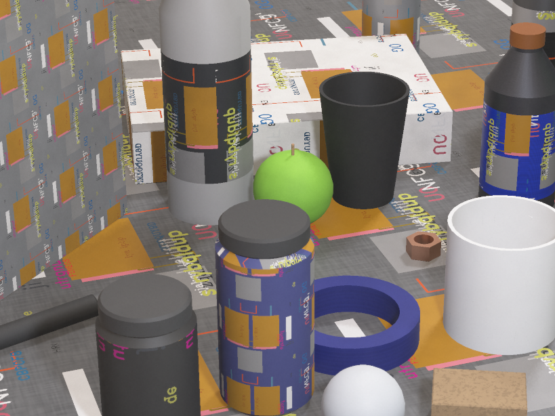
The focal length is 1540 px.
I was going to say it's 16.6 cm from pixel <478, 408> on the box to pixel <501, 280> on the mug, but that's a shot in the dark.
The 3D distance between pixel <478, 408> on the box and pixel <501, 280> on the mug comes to 12.4 cm.
